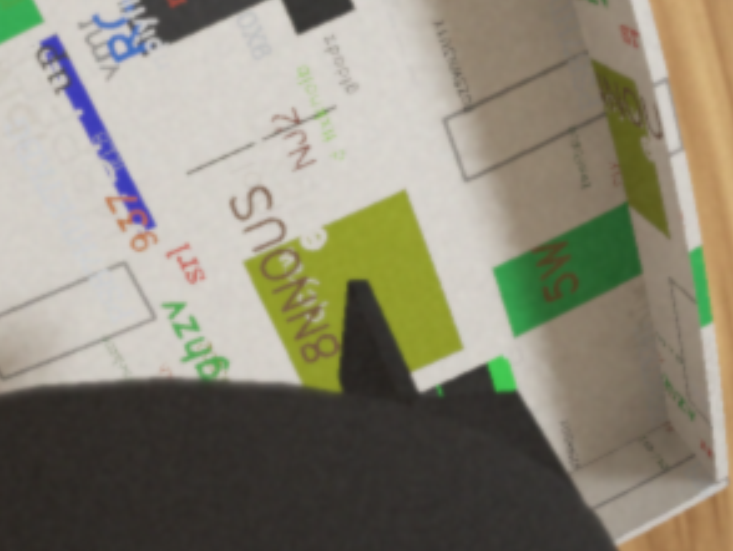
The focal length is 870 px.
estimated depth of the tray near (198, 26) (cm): 15.3
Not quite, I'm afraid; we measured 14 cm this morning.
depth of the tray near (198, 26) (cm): 14
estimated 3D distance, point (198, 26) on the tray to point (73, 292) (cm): 5.6
